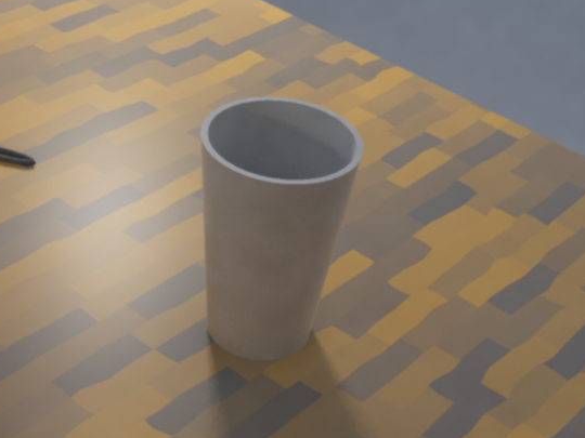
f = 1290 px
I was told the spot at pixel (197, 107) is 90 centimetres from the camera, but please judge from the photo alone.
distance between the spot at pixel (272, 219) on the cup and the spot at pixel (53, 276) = 15 centimetres
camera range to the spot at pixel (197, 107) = 80 centimetres
